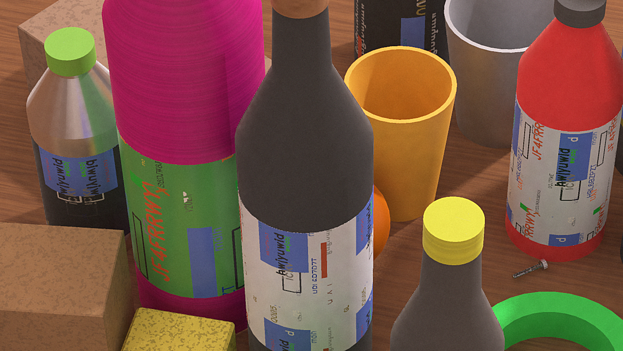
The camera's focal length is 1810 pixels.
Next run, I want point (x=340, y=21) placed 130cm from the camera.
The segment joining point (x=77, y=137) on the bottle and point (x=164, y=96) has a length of 13.2cm.
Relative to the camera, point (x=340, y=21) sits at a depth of 133.8cm.
